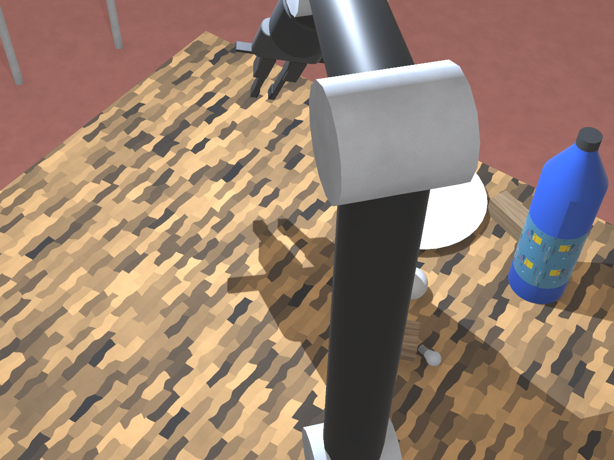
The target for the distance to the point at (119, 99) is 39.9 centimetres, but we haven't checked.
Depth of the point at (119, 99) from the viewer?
158.7 centimetres
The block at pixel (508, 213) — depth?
137.7 centimetres
